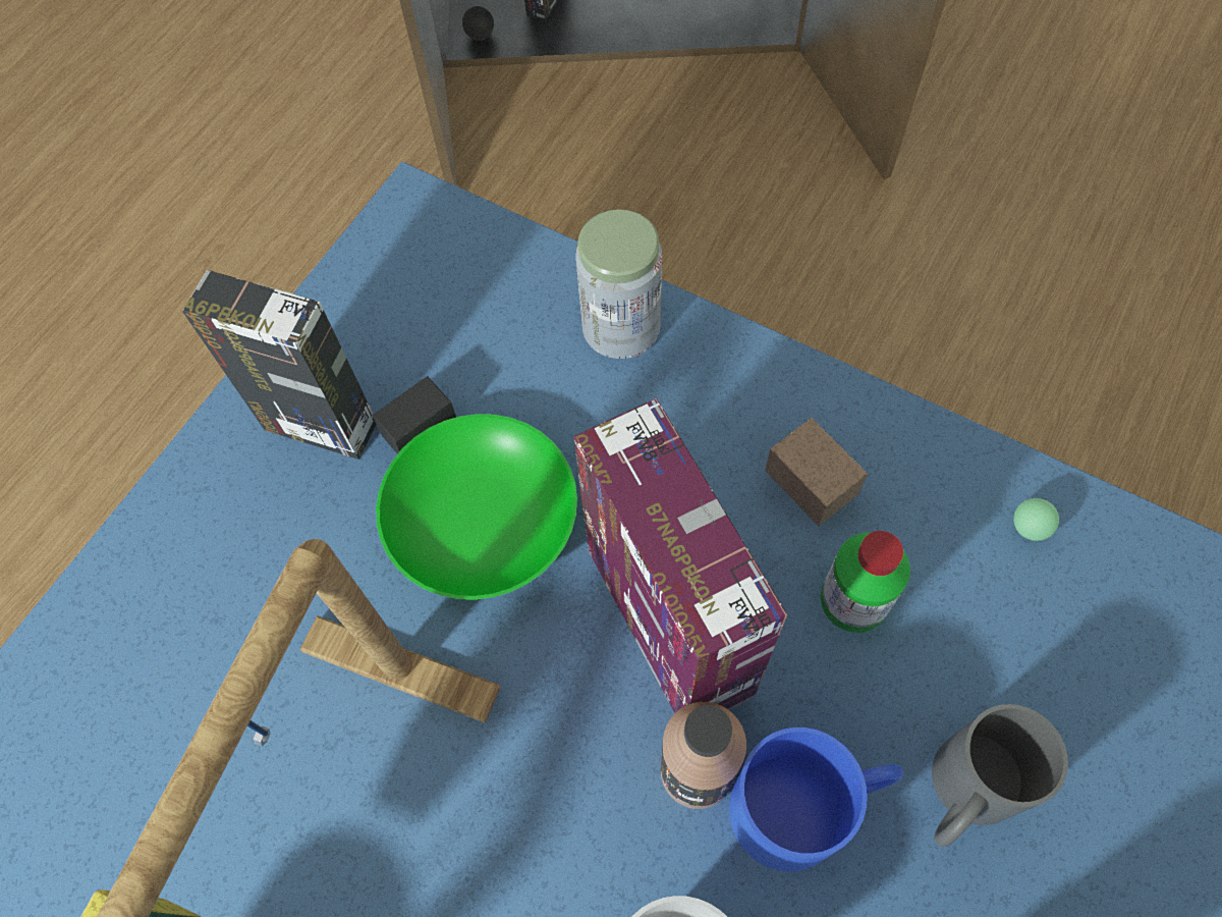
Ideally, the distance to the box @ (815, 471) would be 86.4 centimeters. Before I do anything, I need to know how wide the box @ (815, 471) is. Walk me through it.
Depth: about 88.0 cm
Opposite edges: (782, 439), (846, 503)
Size in pixels = sqrt((846 - 782)^2 + (503 - 439)^2) = 91 px
Focal length: about 1080 px
Real size = depth * size in pixels / focal length = 88.0 * 91 / 1080 = 7.4 cm
